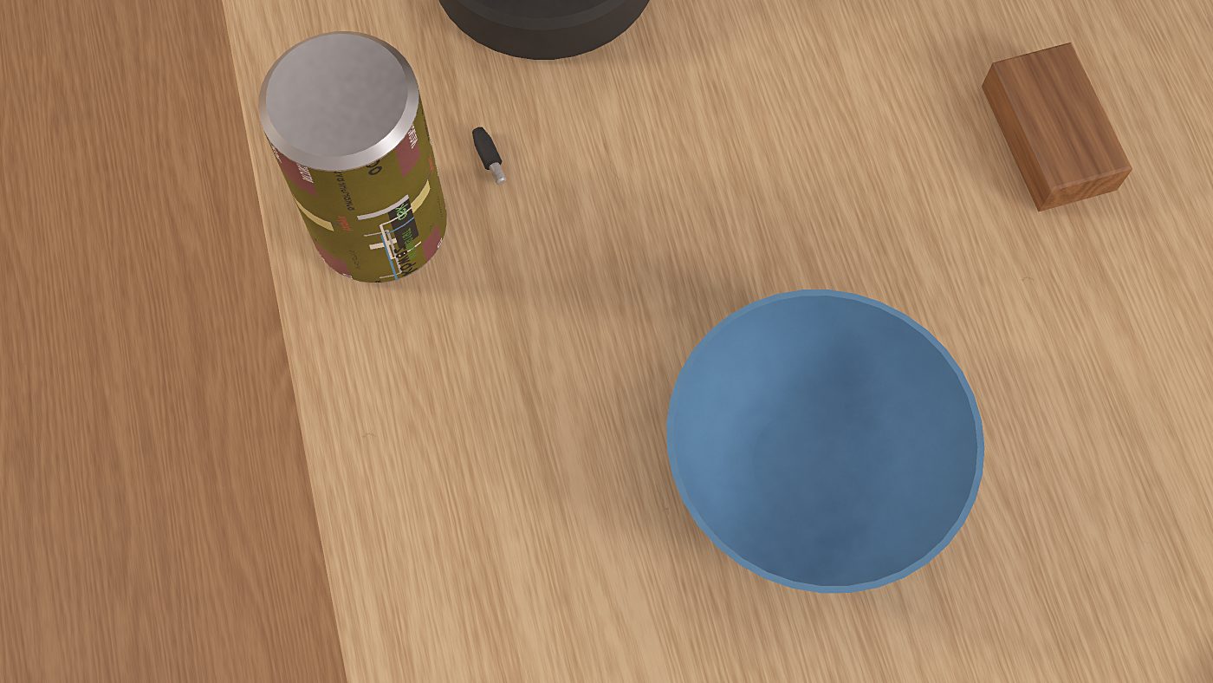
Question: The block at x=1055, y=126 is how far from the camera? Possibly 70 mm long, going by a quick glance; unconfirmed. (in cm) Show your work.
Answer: True span ≈ 7.8 cm
Endpoints: (1023, 54), (1089, 198)
Span in pixels = √((1089 − 1023)² + (198 − 54)²) = 158 px
Focal length ≈ 1420 px
Distance = focal length × true span / span in pixels = 1420 × 7.8 / 158 = 70.1 cm
